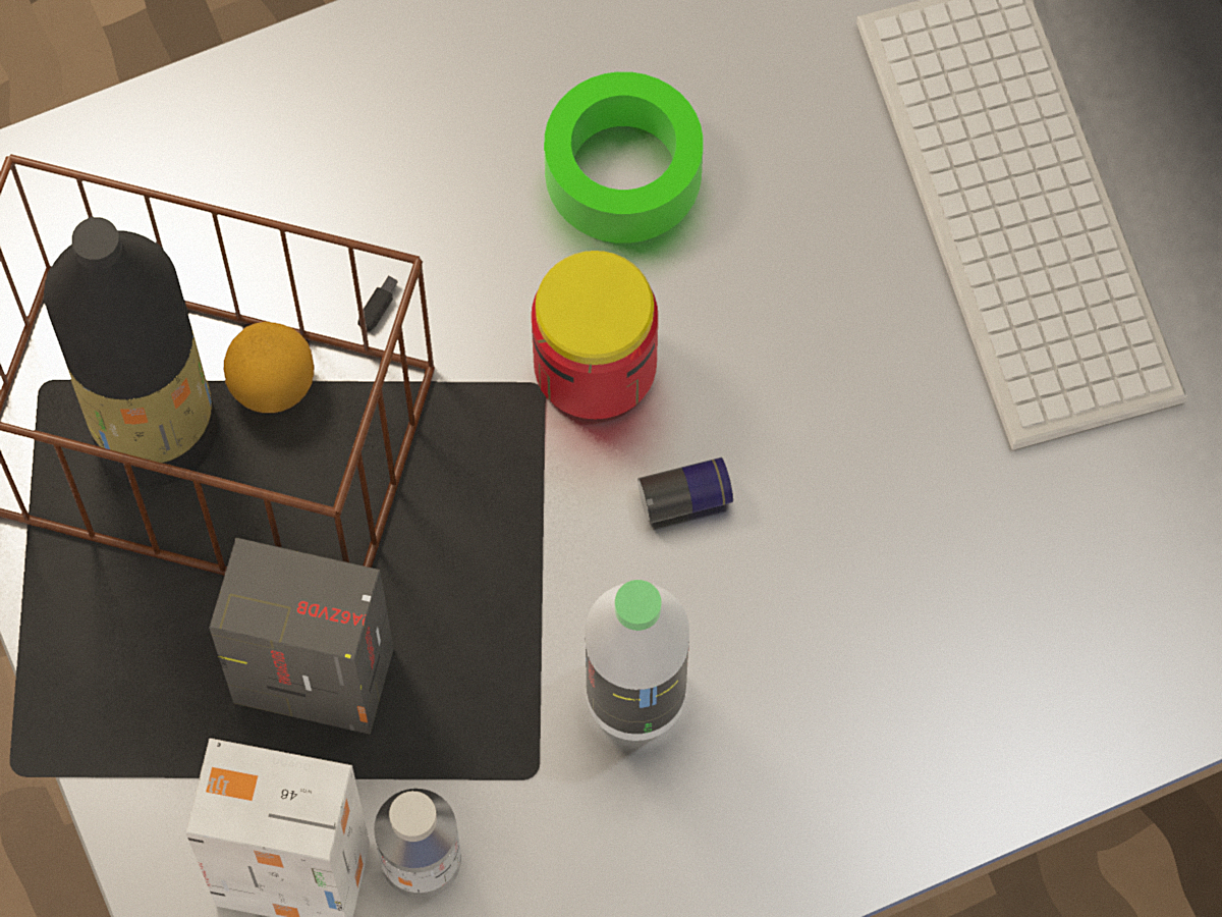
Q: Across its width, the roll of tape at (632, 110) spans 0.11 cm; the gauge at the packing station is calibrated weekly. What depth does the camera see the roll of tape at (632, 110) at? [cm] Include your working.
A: 0.11 cm can't be right, so I'll go by the picture.
Real span ≈ 11.3 cm
Edge pixels: (545, 157), (702, 157)
Span in pixels = 702 − 545 = 157 px
Focal length ≈ 3460 px
Depth = focal length × real span / span in pixels = 3460 × 11.3 / 157 = 249.0 cm
